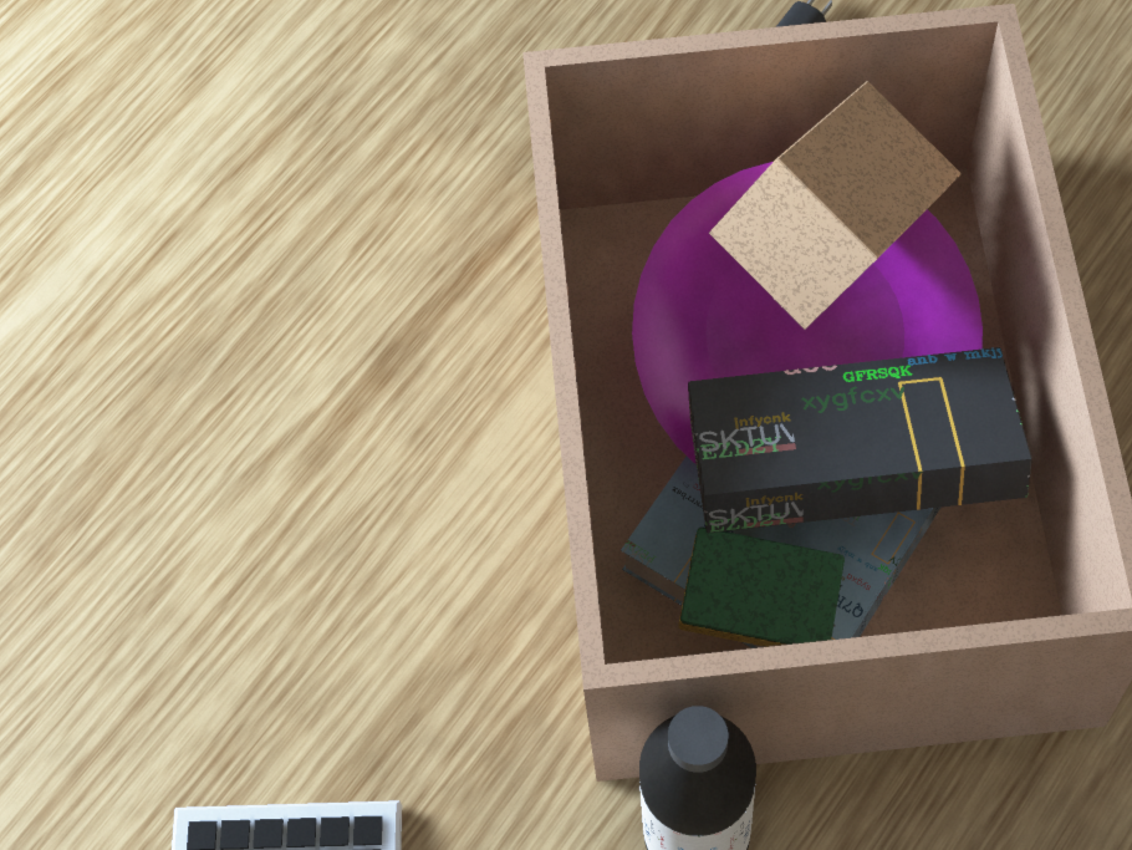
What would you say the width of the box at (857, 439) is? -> 9.1 cm
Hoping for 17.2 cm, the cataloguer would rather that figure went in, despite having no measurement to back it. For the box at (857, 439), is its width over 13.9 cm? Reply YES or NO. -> NO
